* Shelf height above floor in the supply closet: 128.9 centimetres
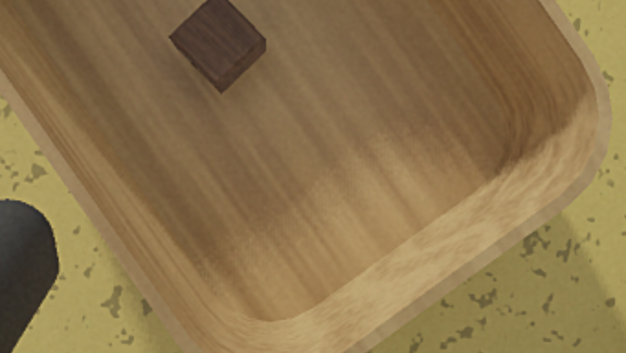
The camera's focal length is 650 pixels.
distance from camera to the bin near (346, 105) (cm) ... 22.7
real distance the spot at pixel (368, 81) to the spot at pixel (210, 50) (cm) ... 5.8
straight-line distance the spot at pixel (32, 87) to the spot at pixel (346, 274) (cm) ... 11.8
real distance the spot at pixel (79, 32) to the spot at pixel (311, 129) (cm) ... 8.7
